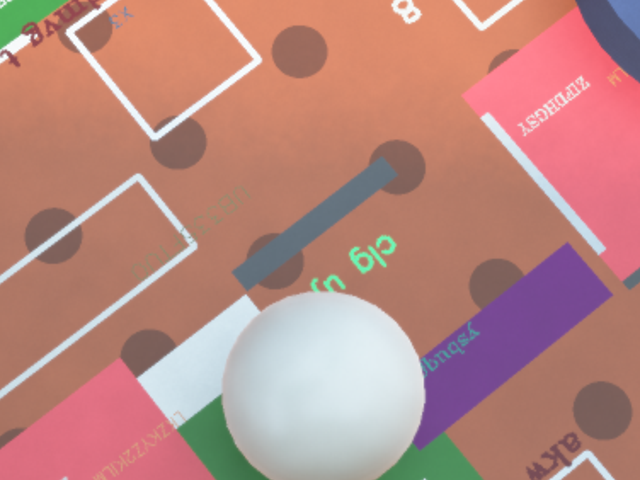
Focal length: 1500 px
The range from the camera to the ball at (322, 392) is 39.2 cm.
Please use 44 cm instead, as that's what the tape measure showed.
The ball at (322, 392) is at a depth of 44 cm.
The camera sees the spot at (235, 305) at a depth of 51 cm.
